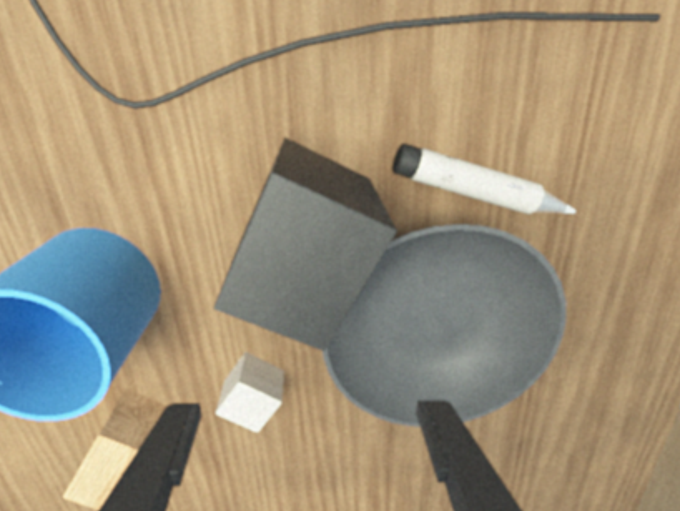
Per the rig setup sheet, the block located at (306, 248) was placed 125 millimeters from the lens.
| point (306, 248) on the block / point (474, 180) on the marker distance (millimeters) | 86 |
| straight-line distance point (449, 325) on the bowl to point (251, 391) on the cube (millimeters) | 105 |
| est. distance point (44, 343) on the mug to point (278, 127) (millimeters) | 144 |
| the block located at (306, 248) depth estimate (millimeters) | 125 |
